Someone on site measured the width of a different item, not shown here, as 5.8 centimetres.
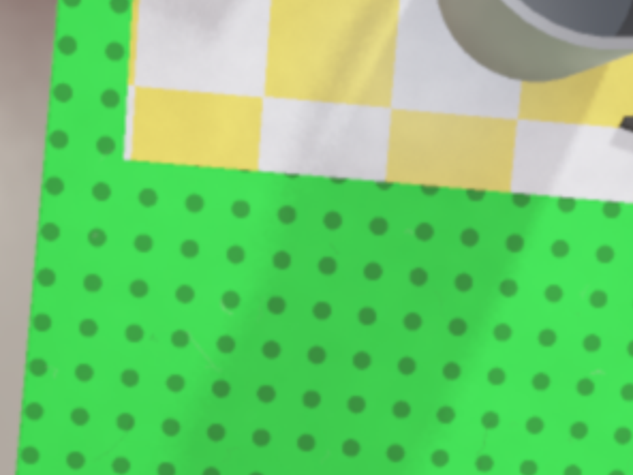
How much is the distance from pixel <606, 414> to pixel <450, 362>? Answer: 6.9 centimetres
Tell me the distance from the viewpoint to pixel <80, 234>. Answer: 31.9 centimetres
